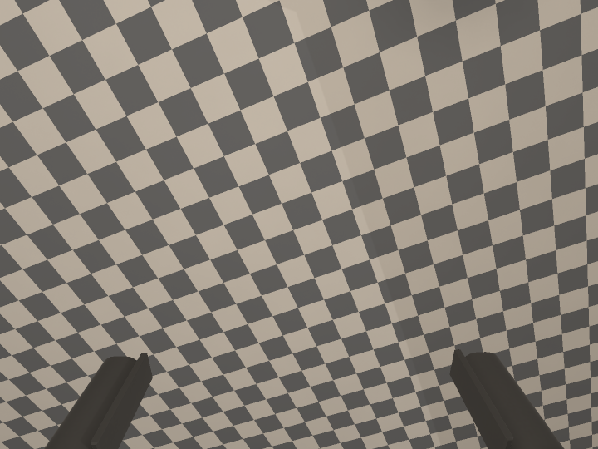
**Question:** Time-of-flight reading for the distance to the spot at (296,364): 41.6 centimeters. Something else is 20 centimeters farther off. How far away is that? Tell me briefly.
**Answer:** It works out to 61.6 centimeters.

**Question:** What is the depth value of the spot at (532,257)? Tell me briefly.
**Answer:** 35.8 centimeters.

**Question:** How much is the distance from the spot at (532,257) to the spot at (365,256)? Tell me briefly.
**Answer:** It comes to 17.1 centimeters.

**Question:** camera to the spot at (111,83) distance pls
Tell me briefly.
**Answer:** The camera is 27.9 centimeters from the spot at (111,83).

